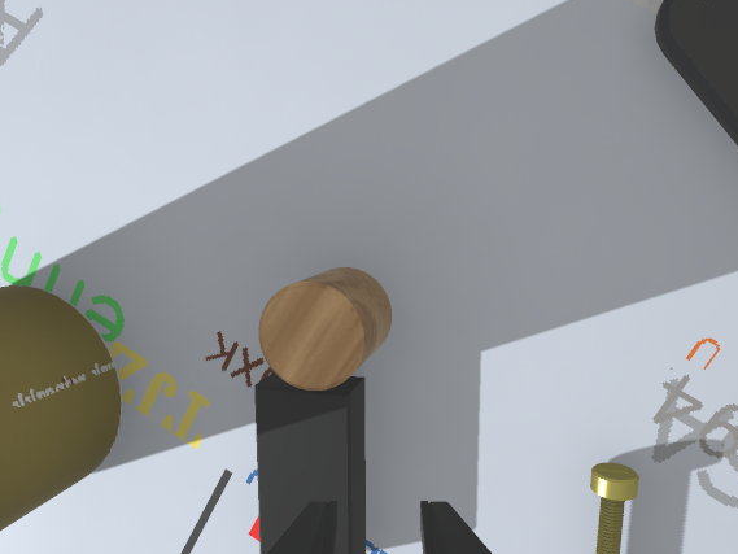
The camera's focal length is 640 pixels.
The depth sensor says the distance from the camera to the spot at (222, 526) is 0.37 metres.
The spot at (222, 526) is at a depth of 0.37 metres.
